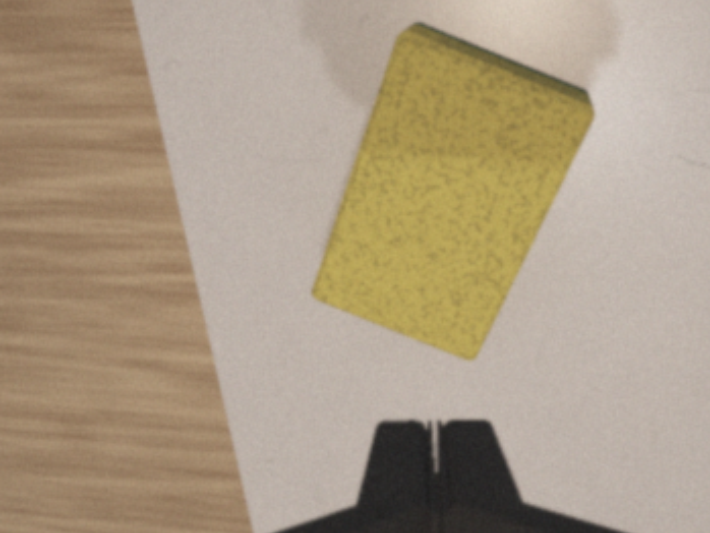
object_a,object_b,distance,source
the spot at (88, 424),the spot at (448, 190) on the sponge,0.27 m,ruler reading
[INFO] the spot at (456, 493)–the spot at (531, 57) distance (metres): 0.213
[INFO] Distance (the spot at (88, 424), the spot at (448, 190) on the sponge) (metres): 0.27
